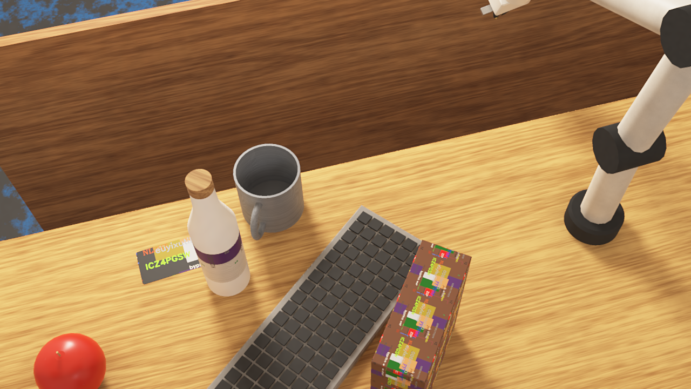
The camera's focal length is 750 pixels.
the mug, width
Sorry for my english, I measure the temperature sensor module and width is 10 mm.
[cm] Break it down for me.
Depth ≈ 101.8 cm
Opposite edges: (238, 197), (301, 182)
Size in pixels = √((301 - 238)² + (197 - 182)²) = 65 px
Real size = depth × size in pixels / focal length = 101.8 × 65 / 750 = 8.8 cm
